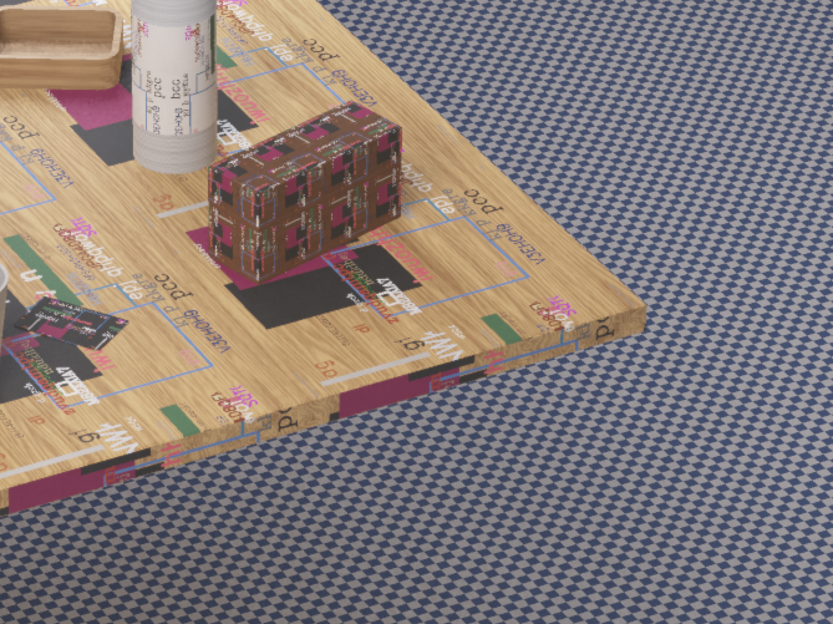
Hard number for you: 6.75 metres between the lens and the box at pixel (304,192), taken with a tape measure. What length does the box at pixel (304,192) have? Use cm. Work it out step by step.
Depth = 675.0 cm, as given
Edges: (208, 237), (401, 148)
Size in the image = √((401 − 208)² + (237 − 148)²) = 213 px
Focal length ≈ 5520 px
Physical size = depth × size in the image ÷ focal length = 675.0 × 213 ÷ 5520 = 26.0 cm
